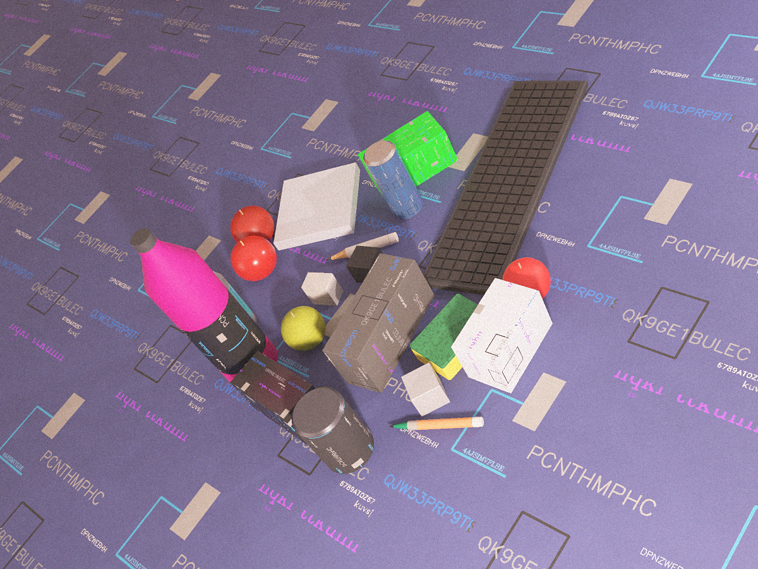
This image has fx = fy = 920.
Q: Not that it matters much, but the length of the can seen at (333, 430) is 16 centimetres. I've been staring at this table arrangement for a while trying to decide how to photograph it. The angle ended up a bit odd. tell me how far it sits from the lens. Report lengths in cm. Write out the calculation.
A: Physical size = 16.0 cm (from the question)
Endpoints: (303, 396), (363, 465)
Apparent size = √((363 − 303)² + (465 − 396)²) = 91 px
Depth = focal length × physical size ÷ apparent size = 920 × 16.0 ÷ 91 = 161.8 cm
